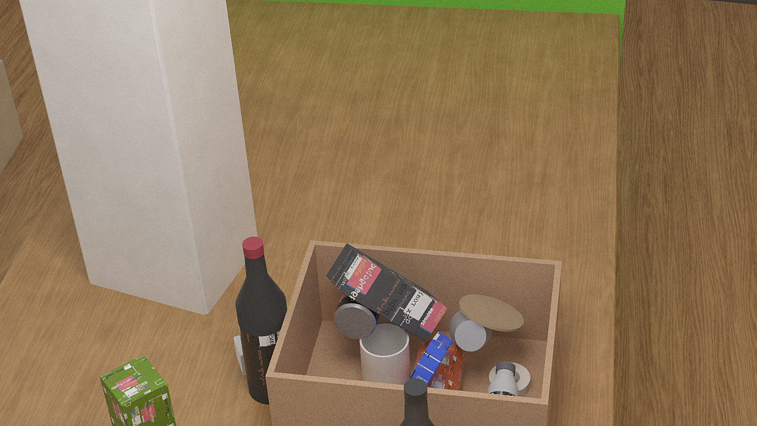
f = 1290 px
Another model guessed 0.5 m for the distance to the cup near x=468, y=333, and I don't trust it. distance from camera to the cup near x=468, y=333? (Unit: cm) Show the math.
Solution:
True size ≈ 4.3 cm
Edge pixels: (459, 346), (474, 322)
Size in pixels = √((474 - 459)² + (346 - 322)²) = 28 px
Depth = focal length × true size / size in pixels = 1290 × 4.3 / 28 = 198.1 cm
